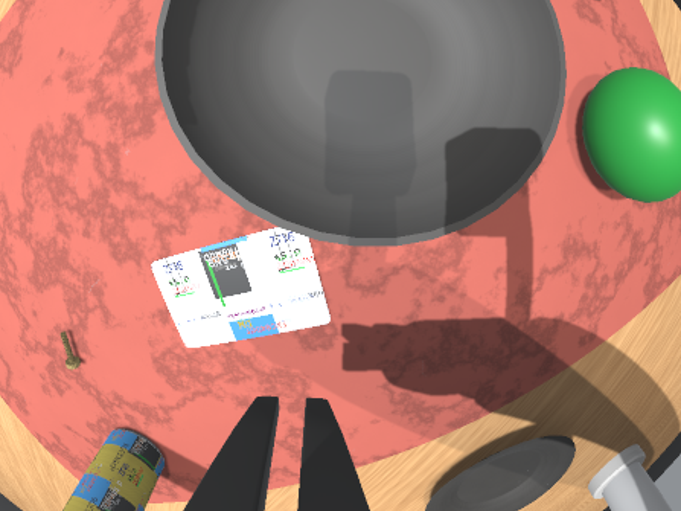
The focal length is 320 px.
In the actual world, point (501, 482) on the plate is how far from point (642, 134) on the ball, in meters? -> 0.29
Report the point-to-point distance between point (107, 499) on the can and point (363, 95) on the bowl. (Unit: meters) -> 0.279
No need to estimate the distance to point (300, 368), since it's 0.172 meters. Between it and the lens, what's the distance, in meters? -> 0.172
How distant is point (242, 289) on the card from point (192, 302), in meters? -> 0.031
